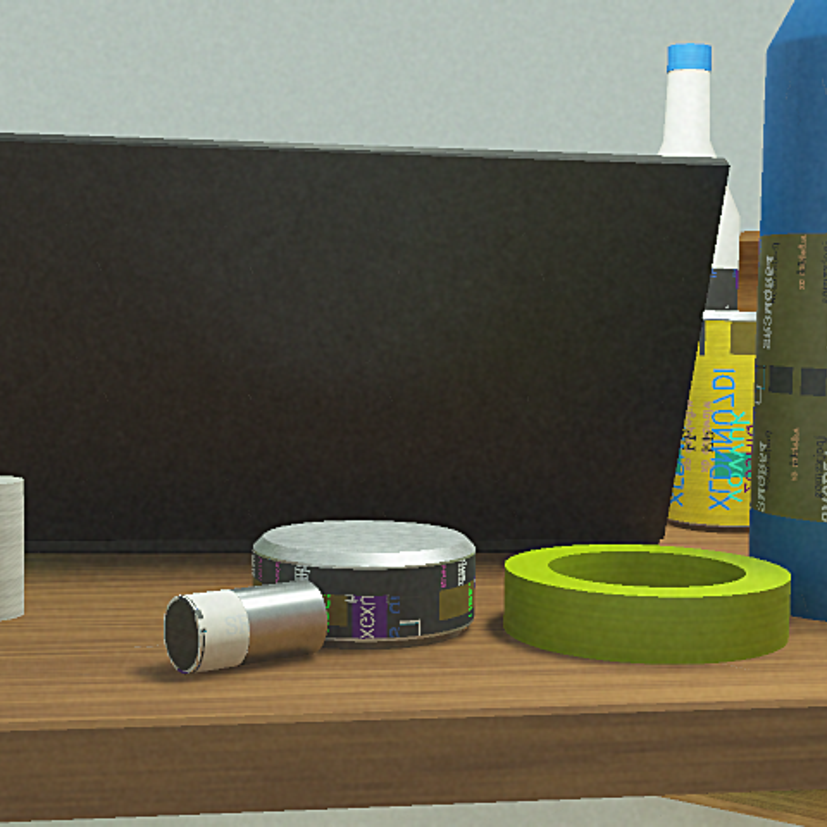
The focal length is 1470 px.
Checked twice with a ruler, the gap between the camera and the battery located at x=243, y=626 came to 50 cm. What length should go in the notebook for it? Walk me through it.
Distance from the camera = 50.0 cm (your figure)
Edge pixels: (163, 637), (326, 616)
Size in the image = √((326 - 163)² + (637 - 616)²) = 164 px
Real size = distance from the camera · size in the image / focal length = 50.0 · 164 / 1470 = 5.6 cm
